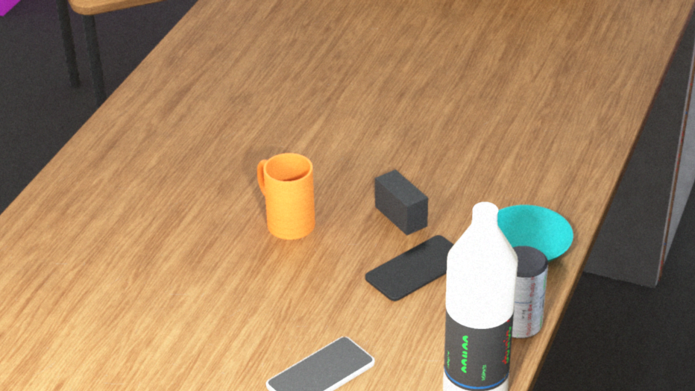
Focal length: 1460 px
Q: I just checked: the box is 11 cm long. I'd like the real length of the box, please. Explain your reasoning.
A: Physical size ≈ 11.0 cm (as stated)
No estimate is needed, so the answer is 11.0 cm.
